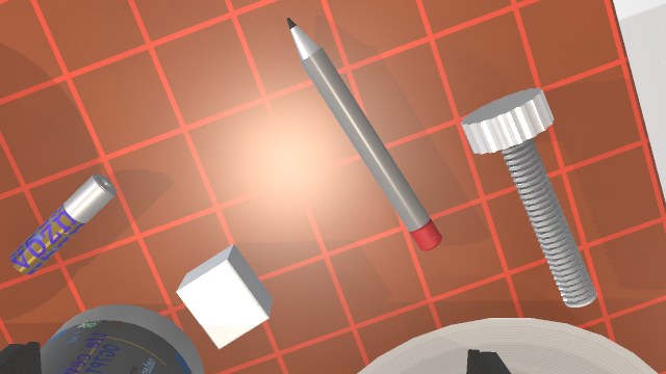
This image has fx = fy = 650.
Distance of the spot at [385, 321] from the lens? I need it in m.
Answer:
The depth is 0.25 m.
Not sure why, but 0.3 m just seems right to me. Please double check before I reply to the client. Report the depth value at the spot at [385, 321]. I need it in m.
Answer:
0.25 m.
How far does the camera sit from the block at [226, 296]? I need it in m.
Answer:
Roughly 0.22 m from the viewpoint.
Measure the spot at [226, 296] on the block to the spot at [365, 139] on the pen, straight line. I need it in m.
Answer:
They're about 0.07 m apart.
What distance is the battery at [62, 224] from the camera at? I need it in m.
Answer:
It's 0.23 m away.
